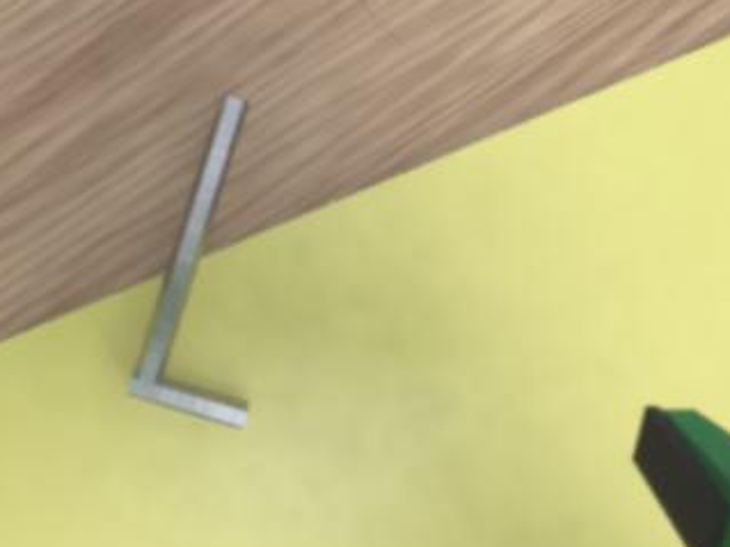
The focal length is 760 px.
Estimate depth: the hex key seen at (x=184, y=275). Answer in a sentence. The depth is 13.3 centimeters.
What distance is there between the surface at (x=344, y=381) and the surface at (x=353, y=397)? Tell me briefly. About 0.4 centimeters.
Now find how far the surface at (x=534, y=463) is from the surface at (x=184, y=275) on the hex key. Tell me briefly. Around 7.6 centimeters.
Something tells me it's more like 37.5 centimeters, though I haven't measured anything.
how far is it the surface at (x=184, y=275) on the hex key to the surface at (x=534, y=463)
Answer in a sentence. I get 7.6 centimeters.
